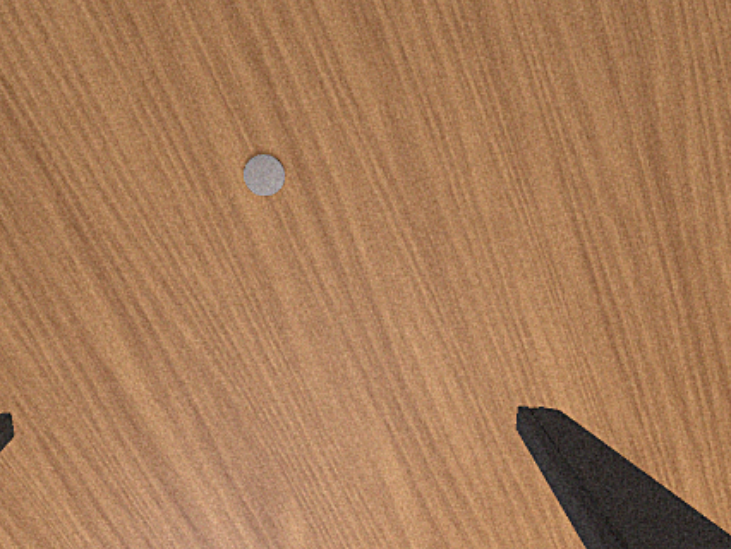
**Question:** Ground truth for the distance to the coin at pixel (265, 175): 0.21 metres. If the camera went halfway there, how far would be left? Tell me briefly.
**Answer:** That comes to 0.105 metres.

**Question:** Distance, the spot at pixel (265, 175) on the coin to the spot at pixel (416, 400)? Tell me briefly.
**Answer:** Straight line: 0.104 metres.

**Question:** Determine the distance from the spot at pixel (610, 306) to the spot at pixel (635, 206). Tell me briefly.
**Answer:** I get 0.038 metres.

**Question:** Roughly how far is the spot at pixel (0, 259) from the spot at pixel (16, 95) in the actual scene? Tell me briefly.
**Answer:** It comes to 0.057 metres.

